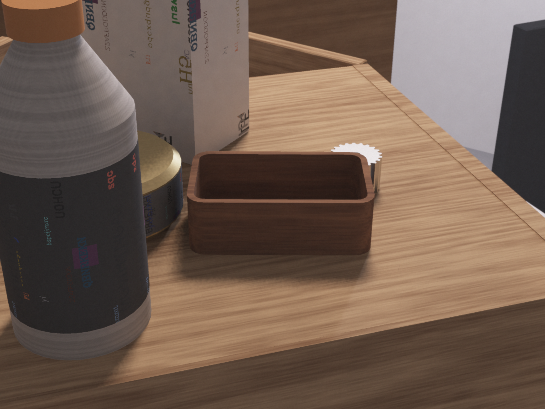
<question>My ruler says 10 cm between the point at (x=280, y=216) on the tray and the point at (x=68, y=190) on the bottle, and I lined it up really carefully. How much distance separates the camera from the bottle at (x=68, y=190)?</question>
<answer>25 cm</answer>
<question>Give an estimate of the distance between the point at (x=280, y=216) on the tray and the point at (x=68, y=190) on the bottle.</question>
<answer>10 cm</answer>
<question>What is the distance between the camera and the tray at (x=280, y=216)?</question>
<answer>32.7 cm</answer>
